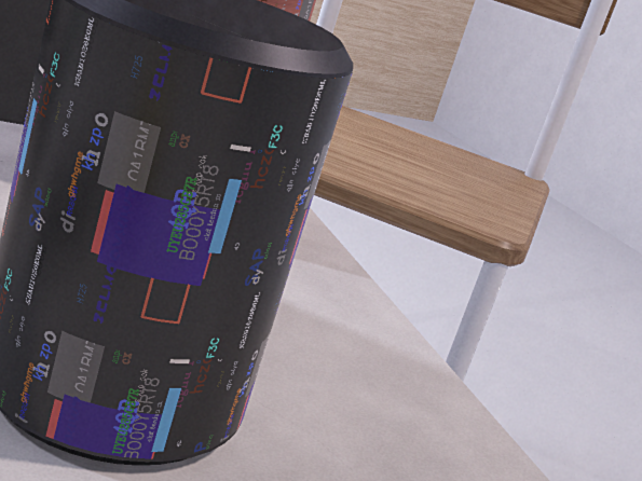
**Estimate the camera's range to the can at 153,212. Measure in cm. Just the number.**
22.9

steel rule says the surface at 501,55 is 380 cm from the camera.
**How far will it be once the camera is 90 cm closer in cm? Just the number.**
290

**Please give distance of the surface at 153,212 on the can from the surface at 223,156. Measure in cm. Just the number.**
2

